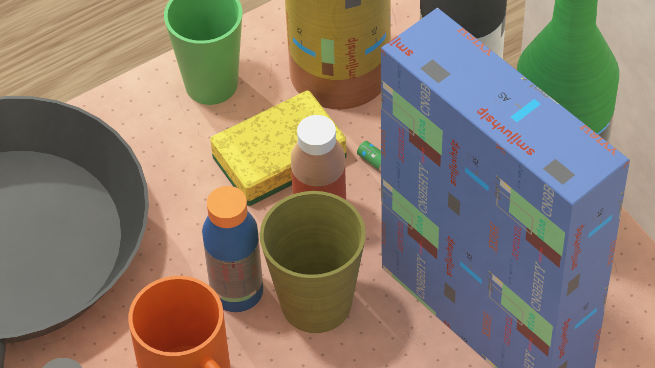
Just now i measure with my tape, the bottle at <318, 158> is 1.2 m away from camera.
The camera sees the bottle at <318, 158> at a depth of 1.2 m.
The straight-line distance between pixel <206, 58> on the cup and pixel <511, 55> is 1 m.
